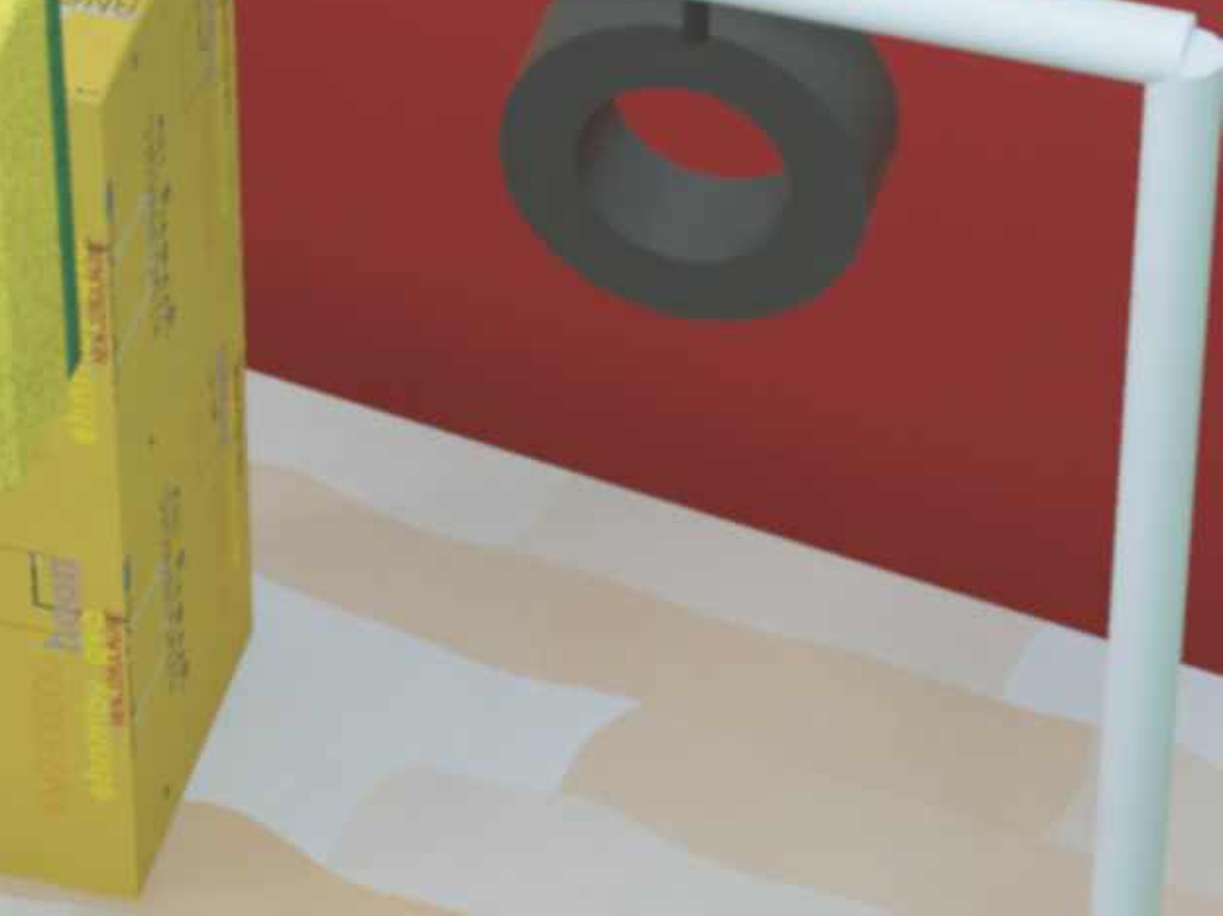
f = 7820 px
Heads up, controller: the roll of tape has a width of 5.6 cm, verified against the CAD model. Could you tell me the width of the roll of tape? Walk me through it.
Actual size = 5.6 cm (your figure)
No estimate is needed, so the answer is 5.6 cm.
